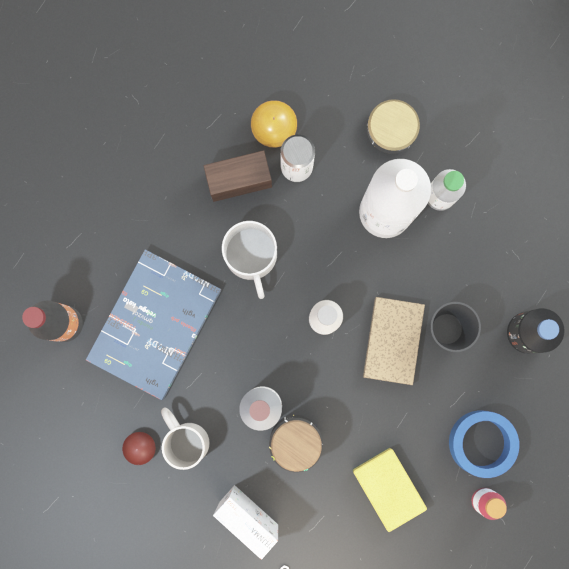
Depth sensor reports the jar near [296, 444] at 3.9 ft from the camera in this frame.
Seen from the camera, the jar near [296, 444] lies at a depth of 3.9 ft.
